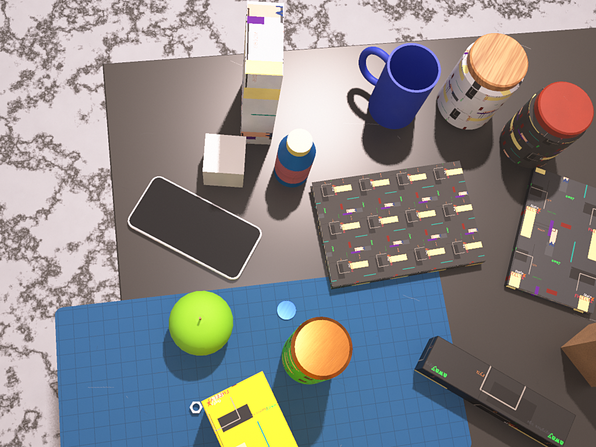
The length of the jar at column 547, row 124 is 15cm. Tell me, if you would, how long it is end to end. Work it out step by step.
True span ≈ 15.0 cm (given)
Answer: 15.0 cm
